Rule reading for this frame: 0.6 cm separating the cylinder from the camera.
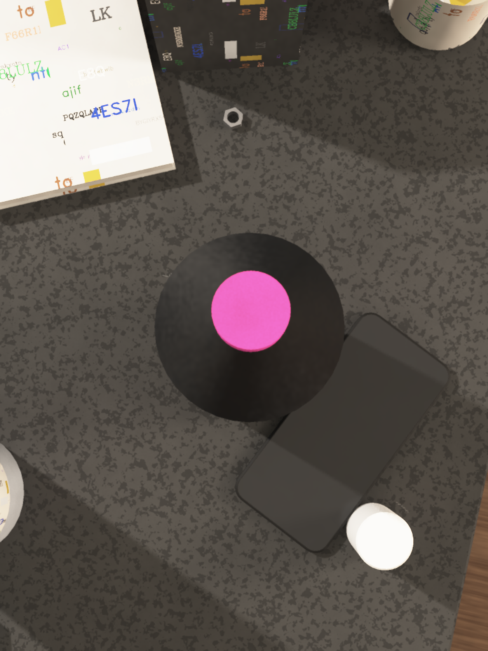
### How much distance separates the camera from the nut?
Around 0.68 m.

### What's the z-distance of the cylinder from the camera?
About 0.6 m, going by the photo. Is 0.6 cm a typo?

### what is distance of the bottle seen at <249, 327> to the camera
Around 0.36 m.

